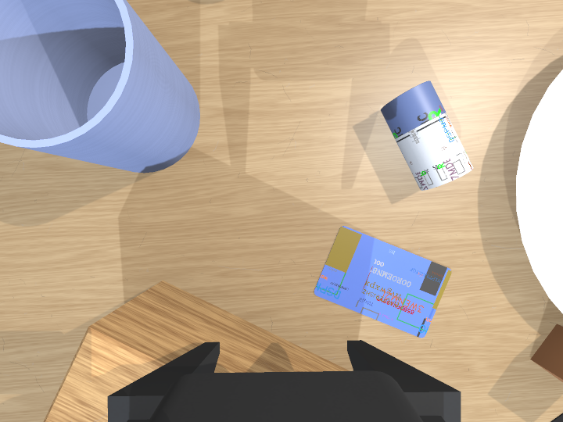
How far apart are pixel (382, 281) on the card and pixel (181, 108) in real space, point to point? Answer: 6.9 inches.
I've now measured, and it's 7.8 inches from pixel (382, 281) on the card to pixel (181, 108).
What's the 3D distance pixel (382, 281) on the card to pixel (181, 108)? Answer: 7.8 inches.
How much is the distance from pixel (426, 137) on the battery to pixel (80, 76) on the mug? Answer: 9.9 inches.
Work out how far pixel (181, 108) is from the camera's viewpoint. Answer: 7.6 inches.
